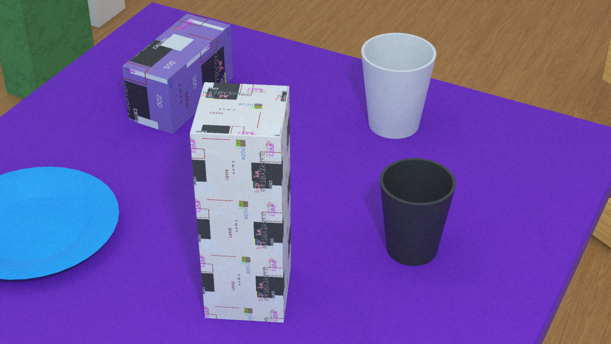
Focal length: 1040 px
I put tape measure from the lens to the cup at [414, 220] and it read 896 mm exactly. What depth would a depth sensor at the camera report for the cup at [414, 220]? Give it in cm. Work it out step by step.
Depth: about 89.6 cm (given)
No estimate is needed, so the answer is 89.6 cm.
